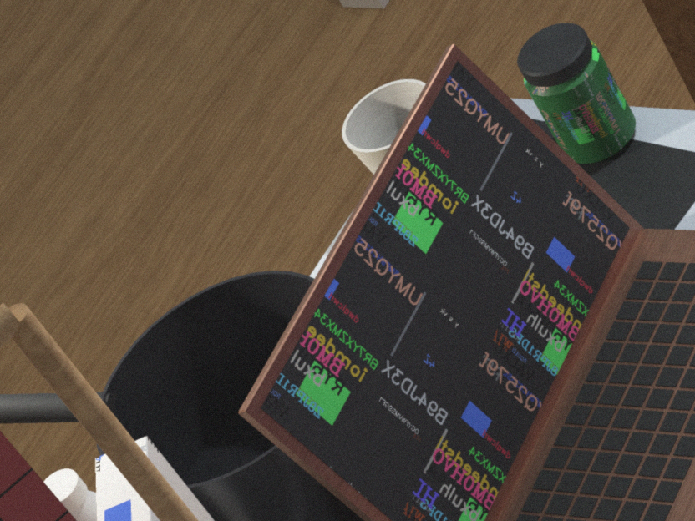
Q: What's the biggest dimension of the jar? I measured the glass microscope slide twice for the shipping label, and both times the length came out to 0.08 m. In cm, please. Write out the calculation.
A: Distance ≈ 199.0 cm
Endpoints: (540, 30), (611, 155)
Size in pixels = √((611 − 540)² + (155 − 30)²) = 144 px
Focal length ≈ 2640 px
Real size = distance × size in pixels / focal length = 199.0 × 144 / 2640 = 10.9 cm
